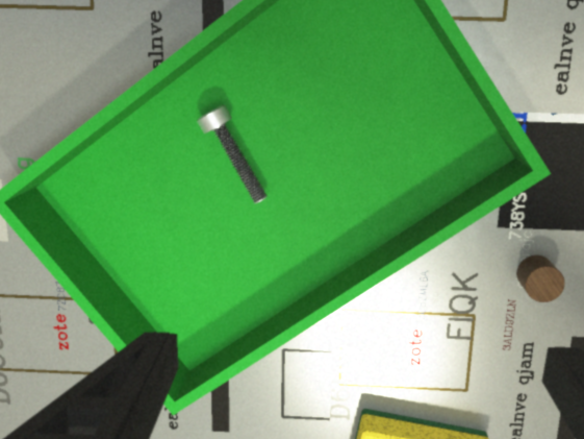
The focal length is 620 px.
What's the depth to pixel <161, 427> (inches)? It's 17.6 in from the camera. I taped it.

17.6 in

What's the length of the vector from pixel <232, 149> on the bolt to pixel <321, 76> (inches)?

2.7 in

